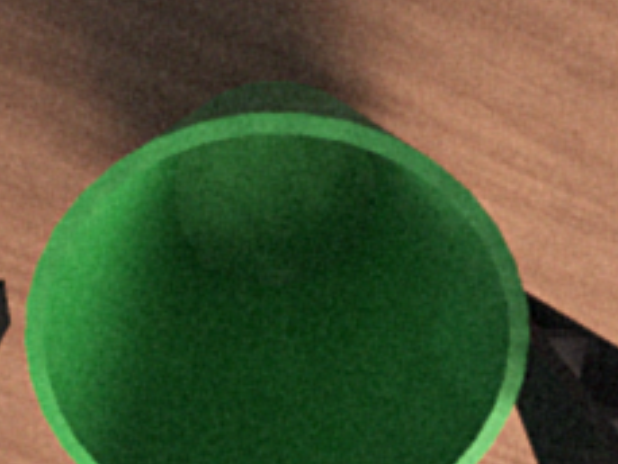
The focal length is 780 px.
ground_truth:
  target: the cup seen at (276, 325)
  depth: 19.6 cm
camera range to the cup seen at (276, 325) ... 19.6 cm
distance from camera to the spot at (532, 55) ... 19.5 cm
